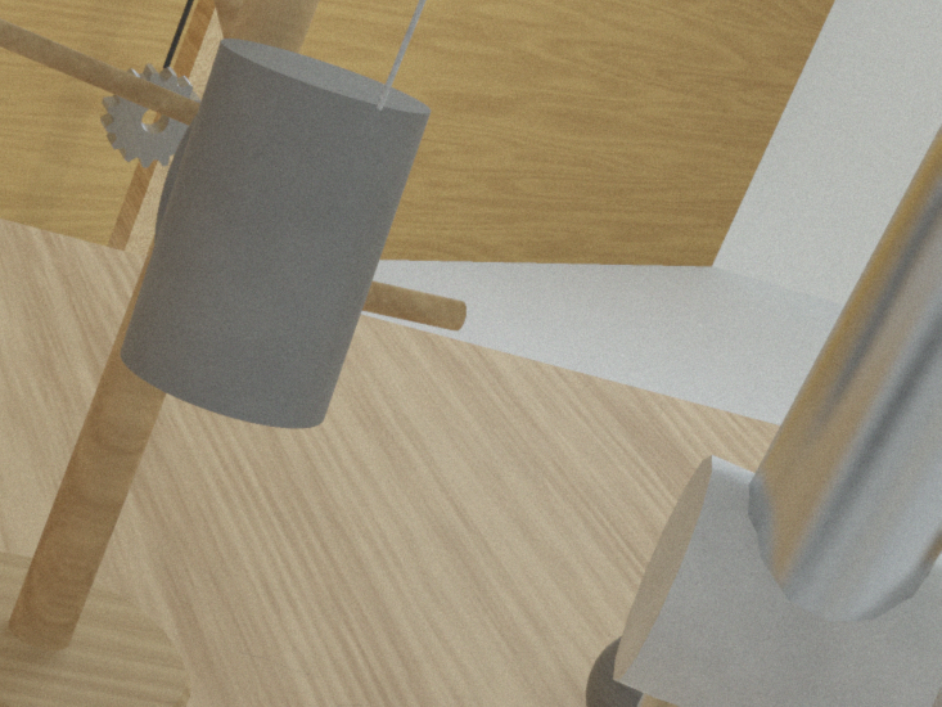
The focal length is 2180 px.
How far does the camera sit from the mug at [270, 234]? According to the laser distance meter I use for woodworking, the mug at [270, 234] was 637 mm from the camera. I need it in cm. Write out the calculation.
Distance ≈ 63.7 cm (from the question)
No estimate is needed, so the answer is 63.7 cm.
